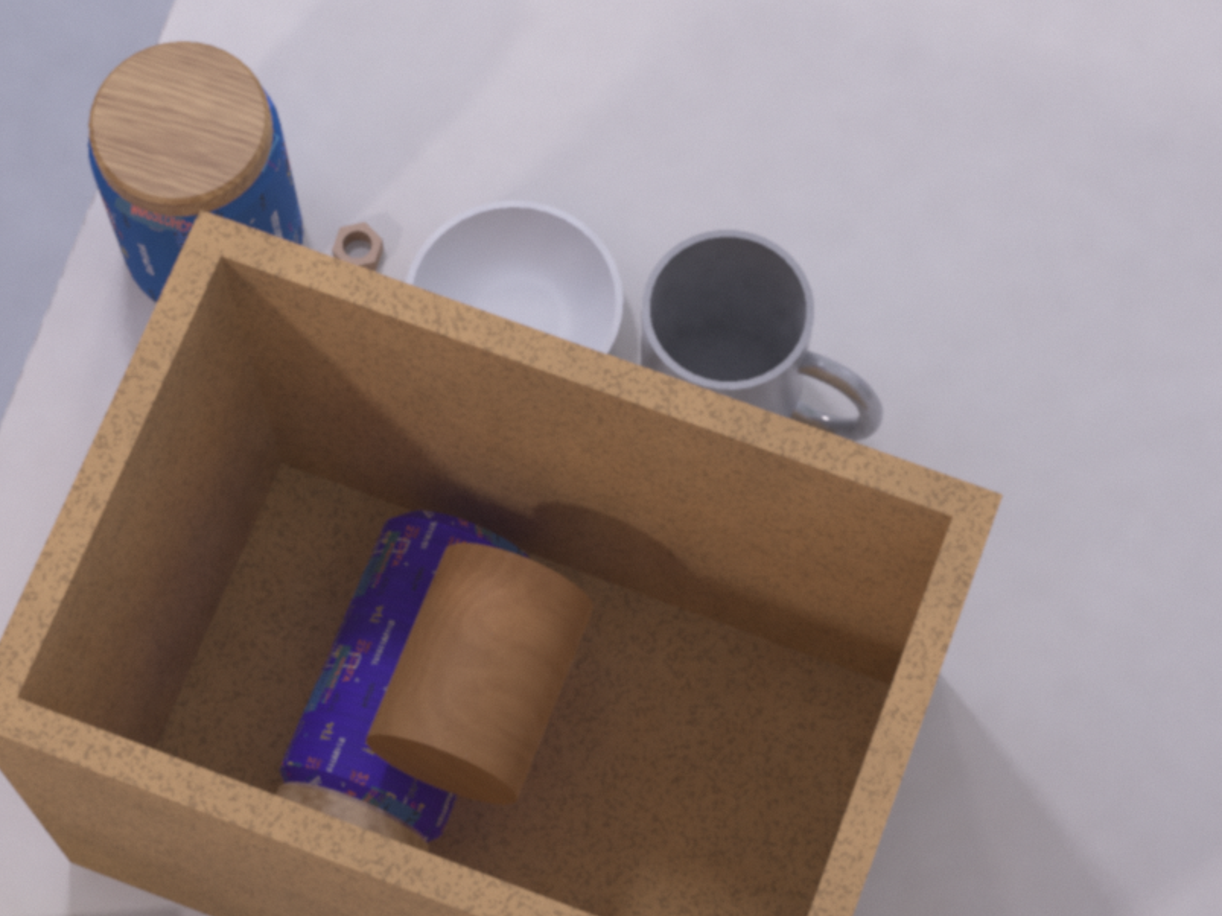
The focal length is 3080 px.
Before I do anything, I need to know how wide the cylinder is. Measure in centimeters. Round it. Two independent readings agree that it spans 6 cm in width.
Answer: 6 cm wide.
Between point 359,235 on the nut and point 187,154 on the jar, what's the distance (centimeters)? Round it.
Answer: I get 13 cm.
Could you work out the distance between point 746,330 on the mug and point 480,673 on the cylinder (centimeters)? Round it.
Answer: I get 24 cm.
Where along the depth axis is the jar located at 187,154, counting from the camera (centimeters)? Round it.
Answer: 120 cm from the camera.
